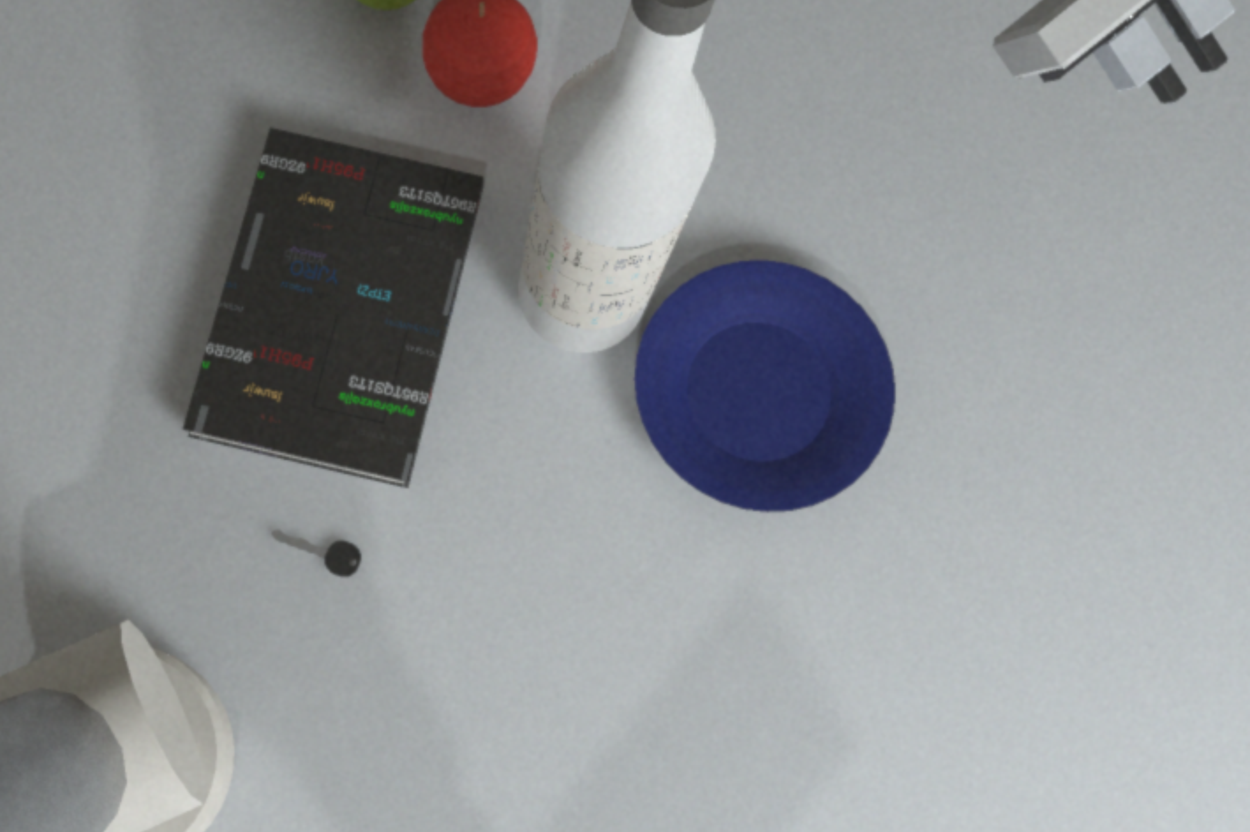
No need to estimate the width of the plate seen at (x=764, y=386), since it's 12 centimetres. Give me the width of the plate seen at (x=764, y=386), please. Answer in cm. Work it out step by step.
Physical size = 12.0 cm, as given
So the width is 12.0 cm.
